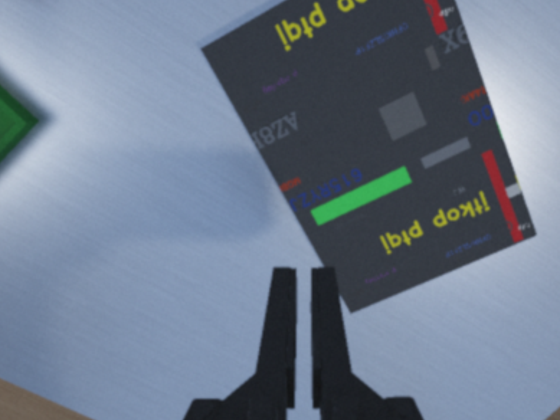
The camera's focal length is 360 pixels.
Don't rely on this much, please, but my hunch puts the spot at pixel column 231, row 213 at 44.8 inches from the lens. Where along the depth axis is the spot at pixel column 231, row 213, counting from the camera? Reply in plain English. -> 9.4 inches.
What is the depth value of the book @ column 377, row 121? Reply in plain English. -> 7.7 inches, roughly.
